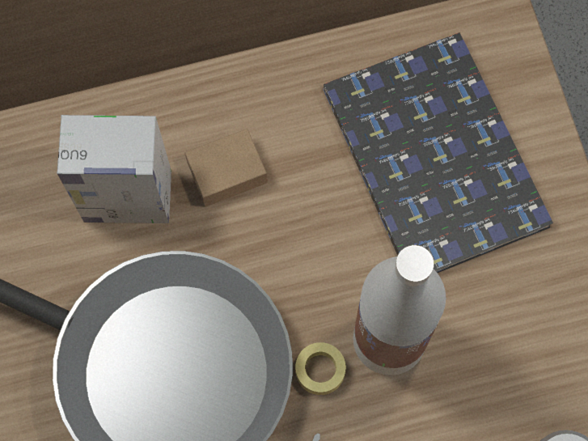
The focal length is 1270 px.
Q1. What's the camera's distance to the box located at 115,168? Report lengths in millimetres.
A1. 1210

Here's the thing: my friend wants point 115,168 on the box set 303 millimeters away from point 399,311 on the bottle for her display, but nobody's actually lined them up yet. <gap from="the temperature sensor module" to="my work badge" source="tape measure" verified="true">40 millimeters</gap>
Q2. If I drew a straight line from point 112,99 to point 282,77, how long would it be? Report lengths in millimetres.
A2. 190

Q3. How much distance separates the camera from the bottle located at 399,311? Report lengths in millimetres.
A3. 1106

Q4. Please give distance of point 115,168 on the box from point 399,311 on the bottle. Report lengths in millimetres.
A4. 310

